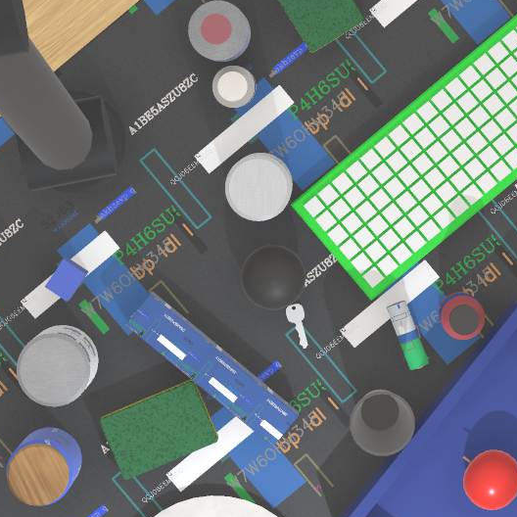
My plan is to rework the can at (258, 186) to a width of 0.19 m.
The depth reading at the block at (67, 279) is 2.84 m.
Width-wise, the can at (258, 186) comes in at 0.07 m.
